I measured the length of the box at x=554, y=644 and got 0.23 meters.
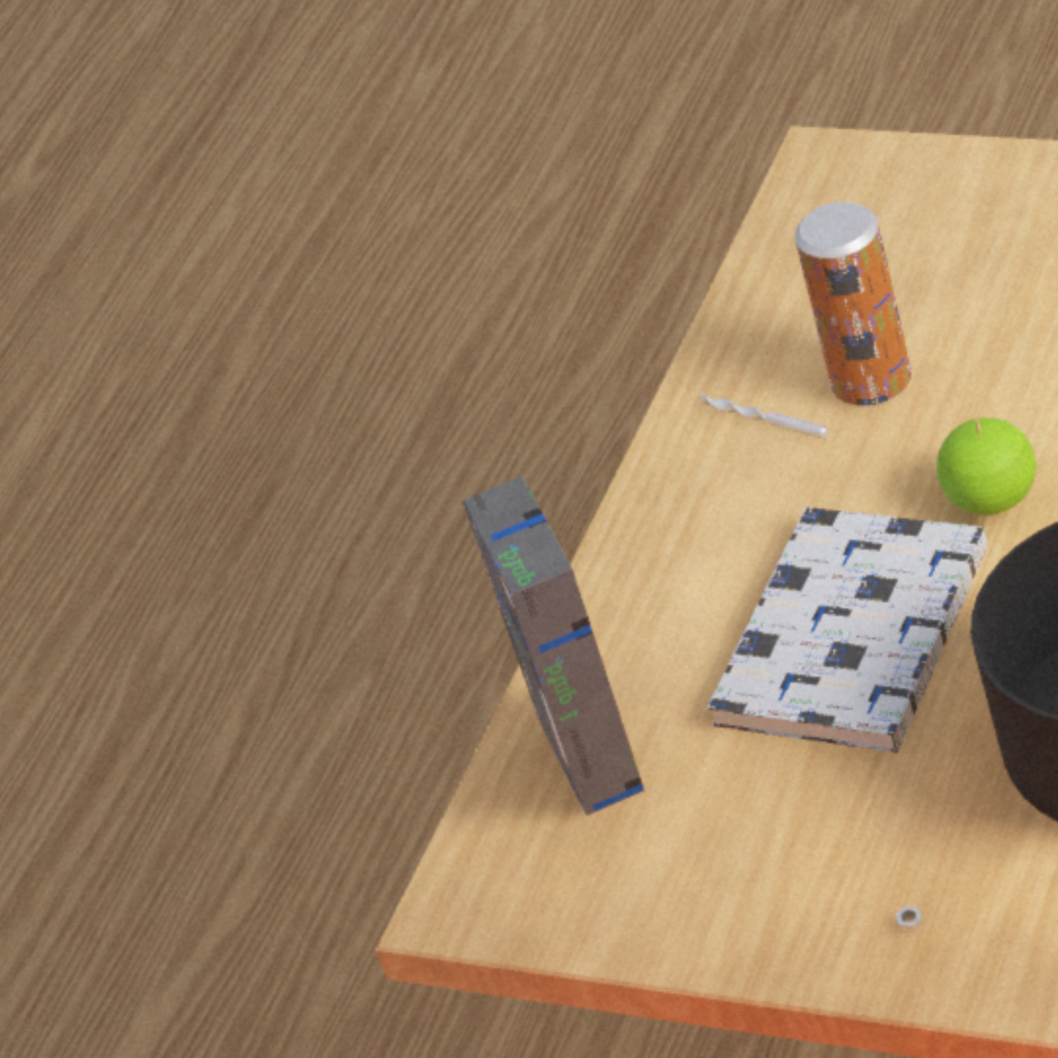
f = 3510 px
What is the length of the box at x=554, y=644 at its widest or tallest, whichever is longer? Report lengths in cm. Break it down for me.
True span ≈ 23.0 cm (given)
There's nothing to calculate: the length is 23.0 cm.
